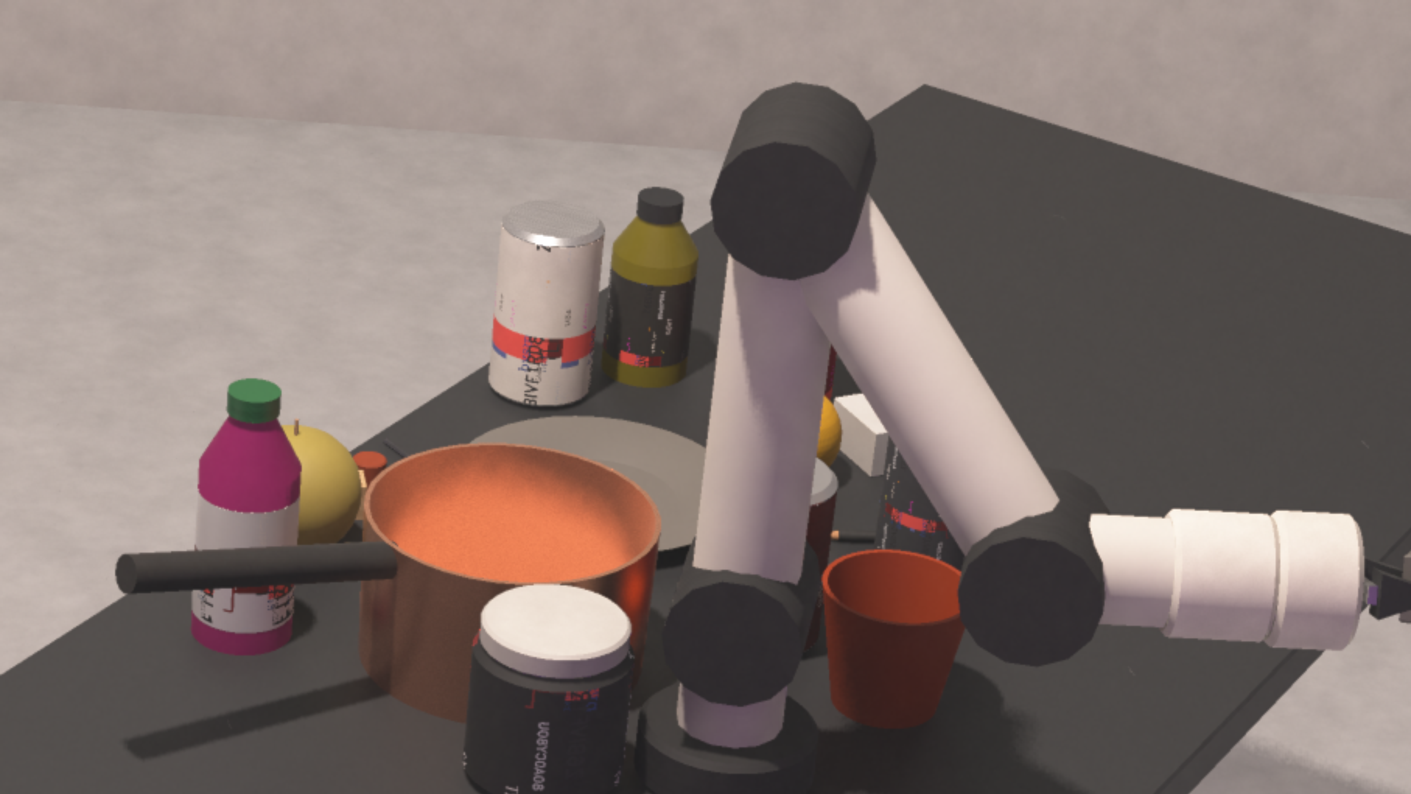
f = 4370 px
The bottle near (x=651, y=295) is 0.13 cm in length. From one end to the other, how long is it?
That 0.13 cm doesn't fit this picture. I'd estimate 0.13 m.

